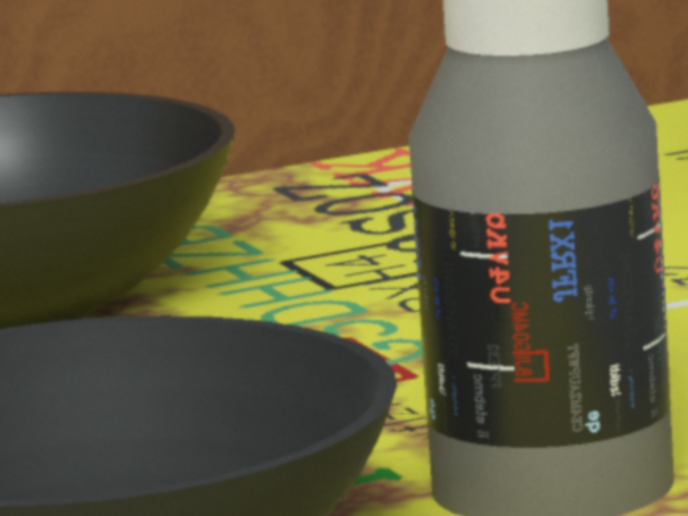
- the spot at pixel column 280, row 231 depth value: 94.2cm.
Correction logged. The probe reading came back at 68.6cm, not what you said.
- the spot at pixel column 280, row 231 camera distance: 68.6cm.
